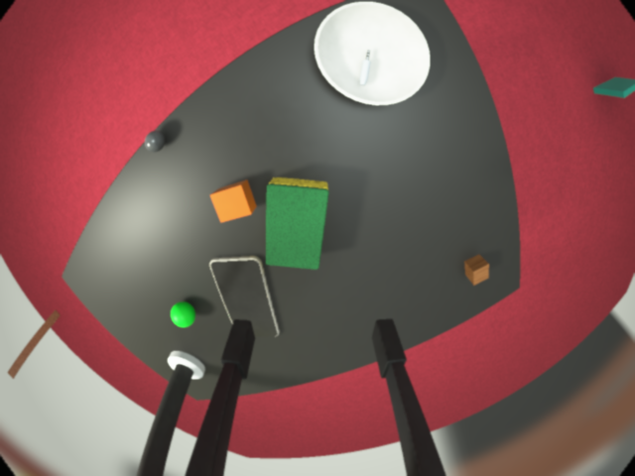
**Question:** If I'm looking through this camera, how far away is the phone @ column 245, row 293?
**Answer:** 13 in

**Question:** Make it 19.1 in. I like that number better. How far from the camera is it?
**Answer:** 13 in

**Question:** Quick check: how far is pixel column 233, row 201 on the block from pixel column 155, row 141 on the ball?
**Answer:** 4.8 in

